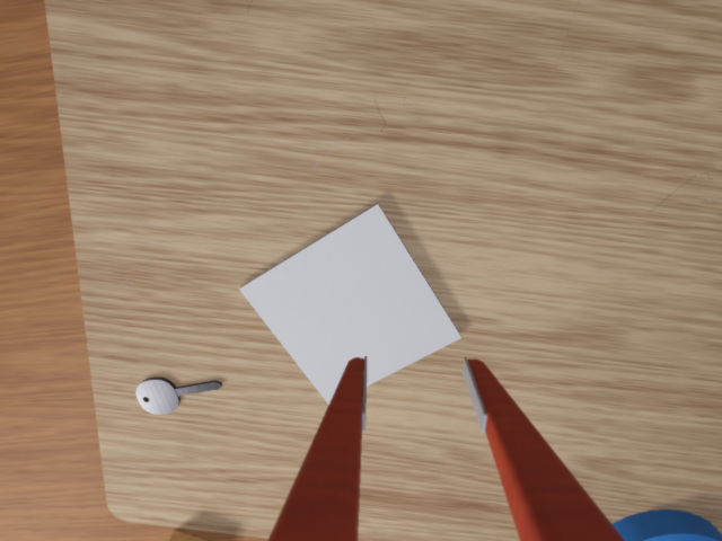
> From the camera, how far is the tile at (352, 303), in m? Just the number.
0.236
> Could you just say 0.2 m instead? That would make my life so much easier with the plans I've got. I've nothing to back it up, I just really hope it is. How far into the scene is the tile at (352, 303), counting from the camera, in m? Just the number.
0.236
